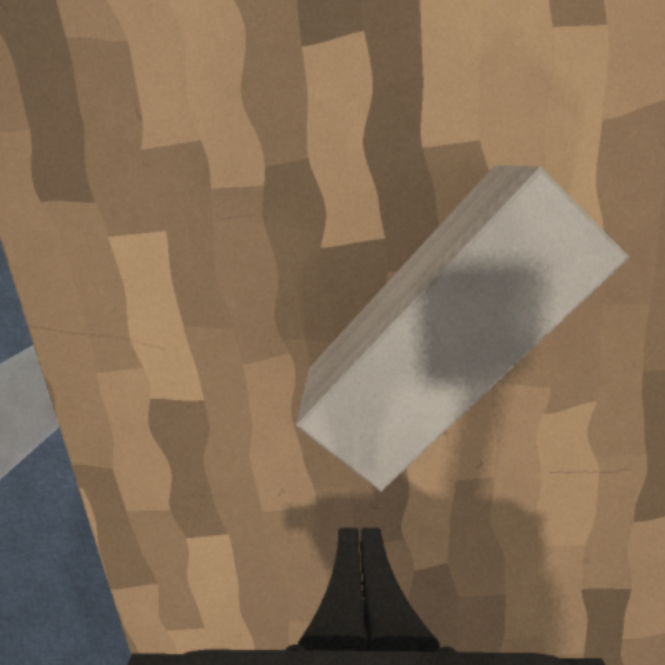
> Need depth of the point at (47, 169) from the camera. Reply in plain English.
The distance from the camera to the point at (47, 169) is 8.8 inches.
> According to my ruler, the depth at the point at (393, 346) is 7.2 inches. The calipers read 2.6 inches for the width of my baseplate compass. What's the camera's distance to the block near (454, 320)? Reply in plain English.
The z-distance from the camera to the block near (454, 320) is 7.1 inches.
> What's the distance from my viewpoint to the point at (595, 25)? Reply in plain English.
The range from the camera to the point at (595, 25) is 8.1 inches.
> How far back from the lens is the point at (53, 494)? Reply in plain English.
In camera coordinates, the point at (53, 494) has a depth of 47.7 inches.
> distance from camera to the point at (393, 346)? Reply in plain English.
The point at (393, 346) is at a depth of 7.2 inches.
